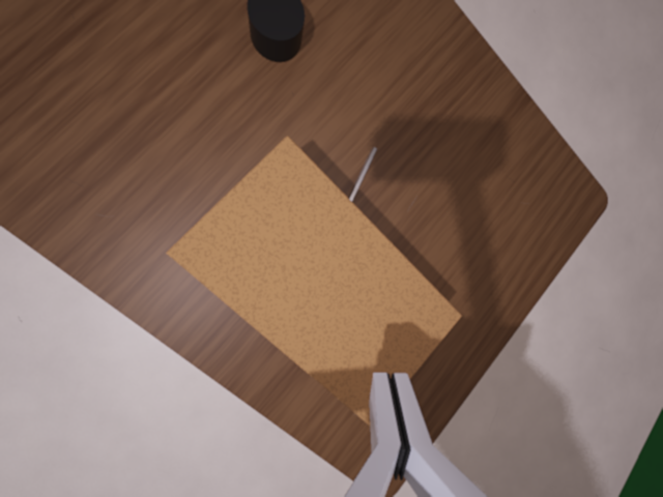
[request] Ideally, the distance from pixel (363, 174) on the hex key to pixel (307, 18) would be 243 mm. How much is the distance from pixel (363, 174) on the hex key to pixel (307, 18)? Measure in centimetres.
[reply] approx. 11.9cm
